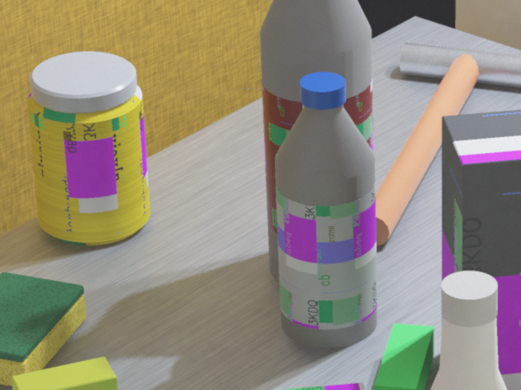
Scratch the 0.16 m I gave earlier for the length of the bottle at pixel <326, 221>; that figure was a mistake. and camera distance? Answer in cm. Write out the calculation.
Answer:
Physical size ~ 19.2 cm
Edges: (322, 72), (330, 347)
Apparent size = sqrt((330 - 322)**2 + (347 - 72)**2) = 275 px
Focal length ~ 2480 px
Depth = focal length * physical size / apparent size = 2480 * 19.2 / 275 = 173.1 cm
